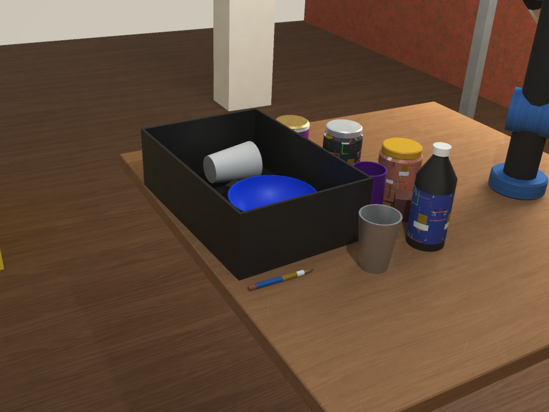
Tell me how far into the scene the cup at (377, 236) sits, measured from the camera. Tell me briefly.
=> It's 986 millimeters away.
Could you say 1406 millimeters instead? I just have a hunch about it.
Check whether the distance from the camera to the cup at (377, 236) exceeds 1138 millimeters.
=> no
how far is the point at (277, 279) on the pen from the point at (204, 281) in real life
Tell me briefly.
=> It's about 1364 millimeters.
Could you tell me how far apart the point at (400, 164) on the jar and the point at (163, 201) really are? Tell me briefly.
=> Roughly 455 millimeters.
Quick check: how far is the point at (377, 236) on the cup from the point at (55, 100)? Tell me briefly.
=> approx 3393 millimeters
